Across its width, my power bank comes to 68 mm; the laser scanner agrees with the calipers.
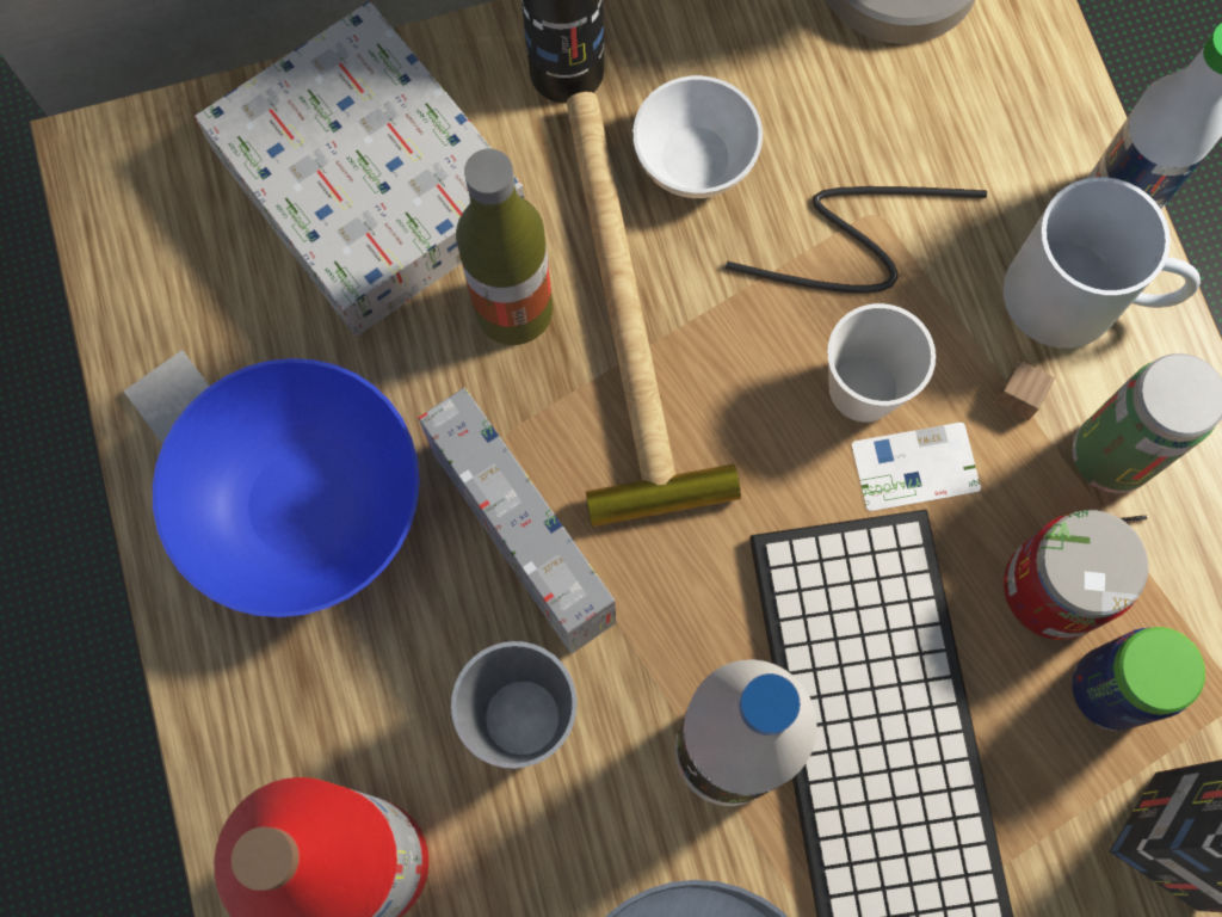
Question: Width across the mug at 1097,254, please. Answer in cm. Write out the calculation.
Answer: Depth ≈ 108.3 cm
Endpoints: (1004, 297), (1166, 225)
Size in the image = √((1166 − 1004)² + (297 − 225)²) = 177 px
Focal length ≈ 1490 px
Actual size = depth × size in the image / focal length = 108.3 × 177 / 1490 = 12.9 cm
